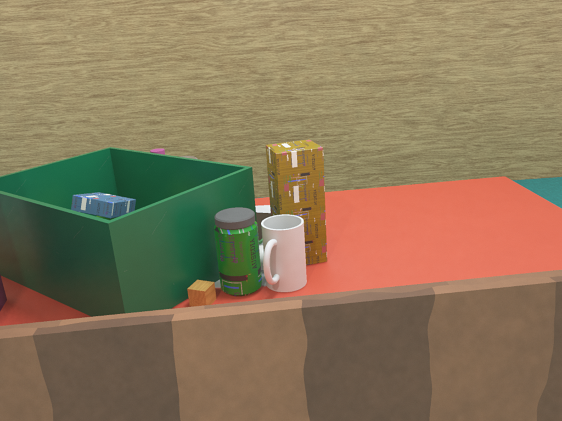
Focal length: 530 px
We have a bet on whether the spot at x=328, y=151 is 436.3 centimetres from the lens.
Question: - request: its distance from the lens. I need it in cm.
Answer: 349.6

